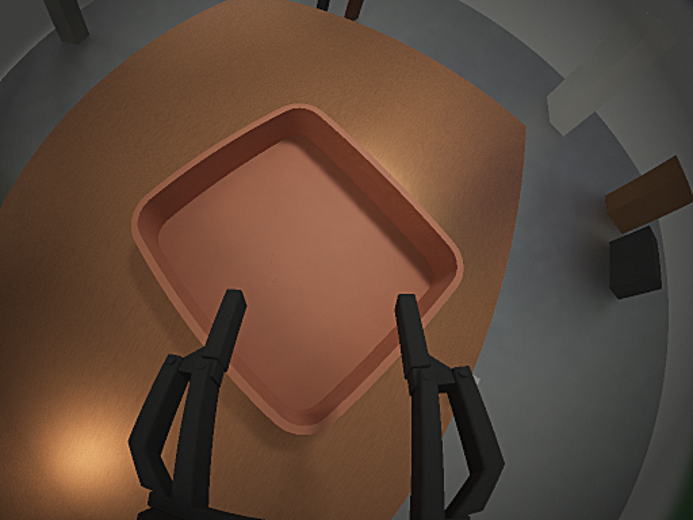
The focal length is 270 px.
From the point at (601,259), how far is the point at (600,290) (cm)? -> 27
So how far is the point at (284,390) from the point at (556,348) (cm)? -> 151
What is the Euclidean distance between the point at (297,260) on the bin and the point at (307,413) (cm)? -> 15
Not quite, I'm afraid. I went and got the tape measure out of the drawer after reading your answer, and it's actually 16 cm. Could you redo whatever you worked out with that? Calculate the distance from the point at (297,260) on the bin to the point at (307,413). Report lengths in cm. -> 16
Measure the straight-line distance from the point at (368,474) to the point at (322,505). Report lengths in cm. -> 7
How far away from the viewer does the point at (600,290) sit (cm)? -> 143
